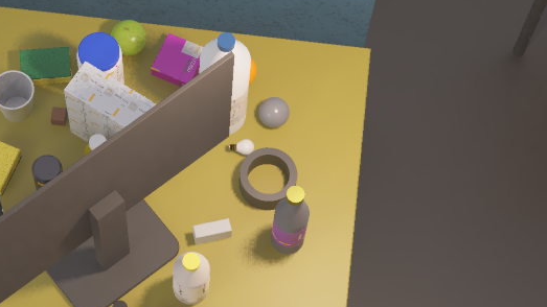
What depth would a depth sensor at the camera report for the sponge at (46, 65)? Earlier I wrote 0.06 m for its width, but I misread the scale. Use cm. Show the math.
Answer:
Real size ~ 9.1 cm
Opposite edges: (21, 67), (70, 64)
Size in the image = sqrt((70 - 21)**2 + (67 - 64)**2) = 49 px
Focal length ~ 1620 px
Depth = focal length * real size / size in the image = 1620 * 9.1 / 49 = 300.9 cm
